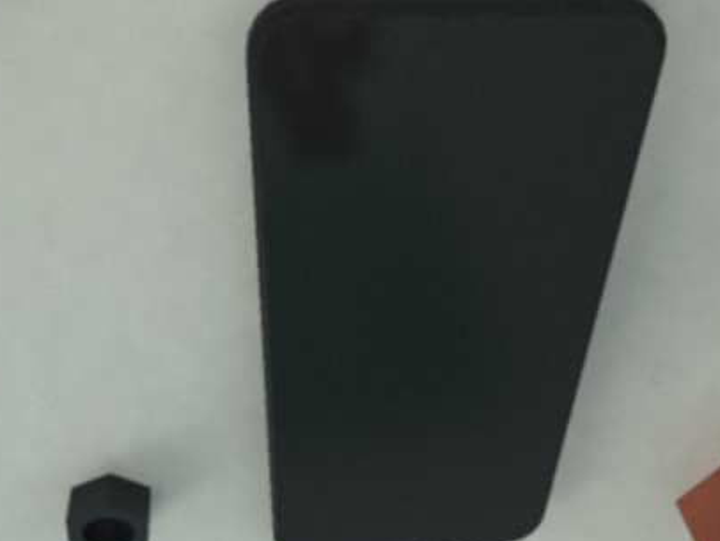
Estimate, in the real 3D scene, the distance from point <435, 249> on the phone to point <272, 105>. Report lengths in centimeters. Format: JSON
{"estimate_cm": 4.5}
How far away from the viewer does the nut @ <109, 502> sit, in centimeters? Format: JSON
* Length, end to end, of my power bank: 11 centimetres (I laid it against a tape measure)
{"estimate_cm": 20.9}
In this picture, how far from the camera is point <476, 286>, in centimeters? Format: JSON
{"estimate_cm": 18.3}
